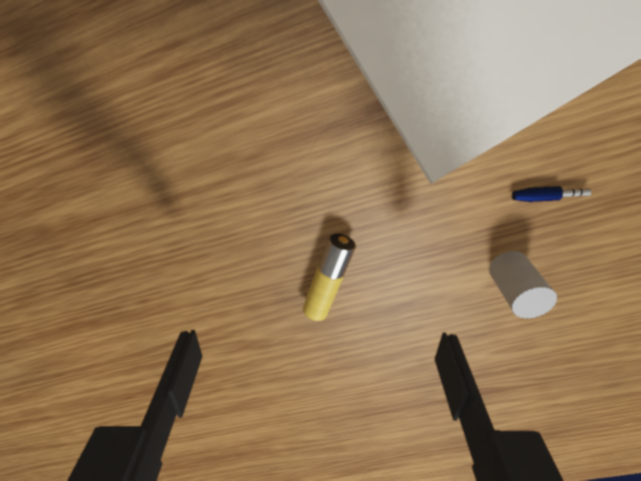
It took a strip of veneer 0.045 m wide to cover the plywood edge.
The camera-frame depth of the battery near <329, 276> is 0.175 m.
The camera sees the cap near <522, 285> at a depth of 0.165 m.
